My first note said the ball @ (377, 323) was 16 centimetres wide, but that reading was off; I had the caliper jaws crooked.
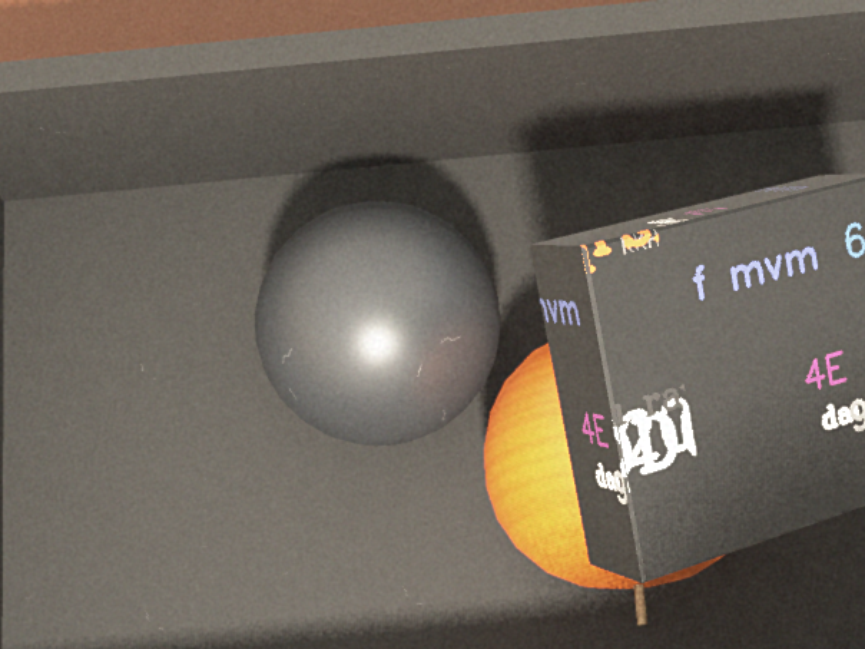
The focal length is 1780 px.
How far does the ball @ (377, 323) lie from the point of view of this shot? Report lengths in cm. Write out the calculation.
Actual size ≈ 6.4 cm
Opposite edges: (255, 323), (499, 323)
Apparent size = 499 − 255 = 244 px
Depth = focal length × actual size / apparent size = 1780 × 6.4 / 244 = 46.7 cm
